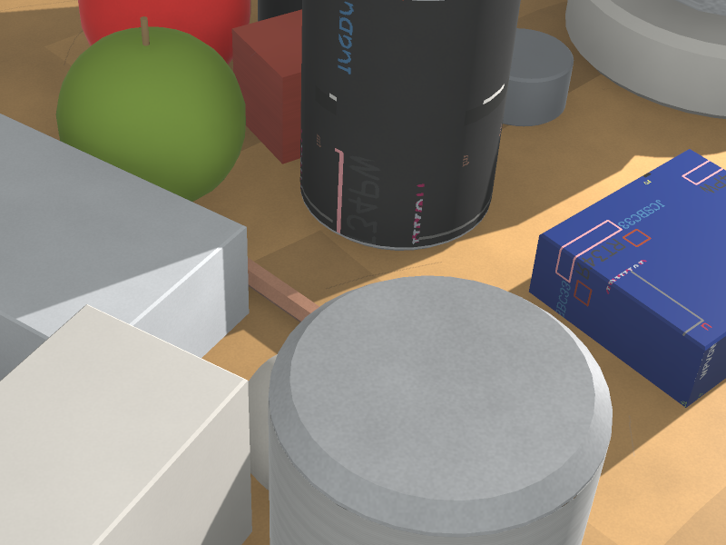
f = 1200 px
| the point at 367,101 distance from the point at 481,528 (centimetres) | 22 |
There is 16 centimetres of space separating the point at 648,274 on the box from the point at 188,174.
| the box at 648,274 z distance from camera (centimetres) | 39 |
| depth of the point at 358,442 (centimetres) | 21 |
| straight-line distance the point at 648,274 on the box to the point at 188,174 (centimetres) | 16 |
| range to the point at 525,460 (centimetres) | 21 |
